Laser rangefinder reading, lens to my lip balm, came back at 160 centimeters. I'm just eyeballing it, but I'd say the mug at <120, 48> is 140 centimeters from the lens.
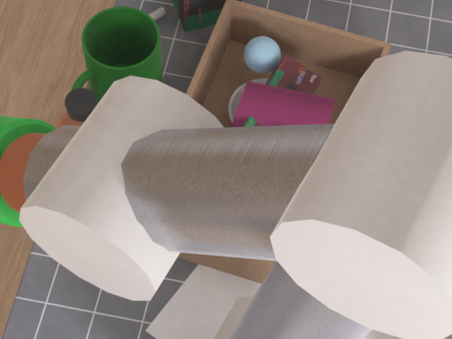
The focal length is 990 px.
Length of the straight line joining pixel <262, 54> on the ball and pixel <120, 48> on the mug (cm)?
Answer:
17.4 centimeters.
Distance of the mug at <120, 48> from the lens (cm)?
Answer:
116.8 centimeters.
